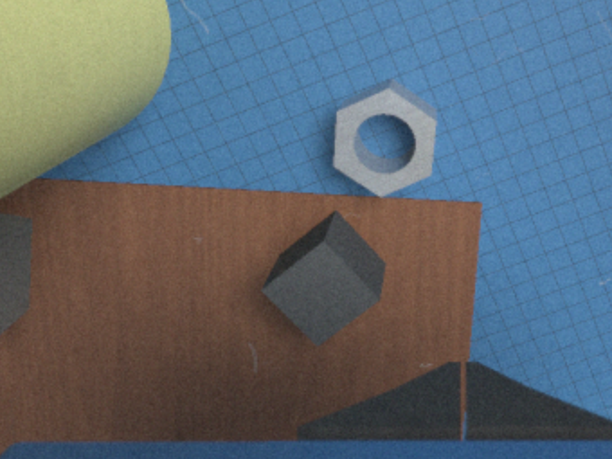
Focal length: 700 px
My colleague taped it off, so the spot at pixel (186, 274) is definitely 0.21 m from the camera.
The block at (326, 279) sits 0.179 m from the camera.
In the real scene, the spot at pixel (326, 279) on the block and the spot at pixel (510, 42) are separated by 0.076 m, point to point.
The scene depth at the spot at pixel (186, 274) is 0.21 m.
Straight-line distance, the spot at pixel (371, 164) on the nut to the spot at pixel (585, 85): 0.06 m.
